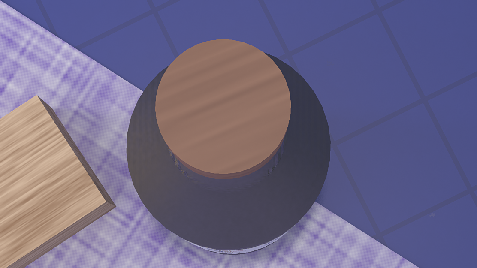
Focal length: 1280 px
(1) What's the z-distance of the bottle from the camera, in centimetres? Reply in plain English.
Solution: The camera is separated from the bottle by 28.2 cm.
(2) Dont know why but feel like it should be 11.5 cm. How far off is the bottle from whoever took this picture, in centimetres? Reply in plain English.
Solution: The scene depth at the bottle is 28.2 cm.
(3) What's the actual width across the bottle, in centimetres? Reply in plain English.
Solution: Edge to edge, the bottle spans 5.9 cm.
